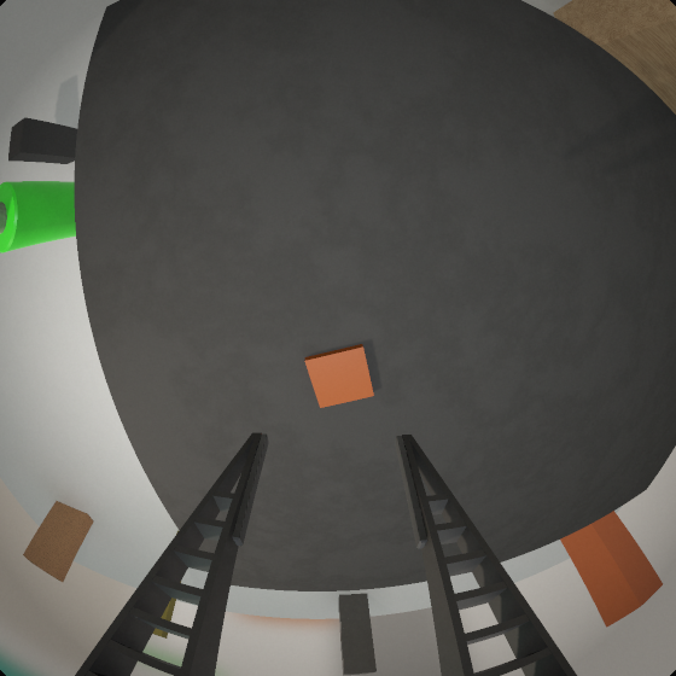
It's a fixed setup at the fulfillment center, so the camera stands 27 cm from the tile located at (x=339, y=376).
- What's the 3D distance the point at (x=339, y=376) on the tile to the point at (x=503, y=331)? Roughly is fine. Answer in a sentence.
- I get 17 cm.
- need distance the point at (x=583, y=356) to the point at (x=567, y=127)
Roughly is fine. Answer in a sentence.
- It comes to 28 cm.
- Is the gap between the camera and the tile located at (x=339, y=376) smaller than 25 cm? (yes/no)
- no
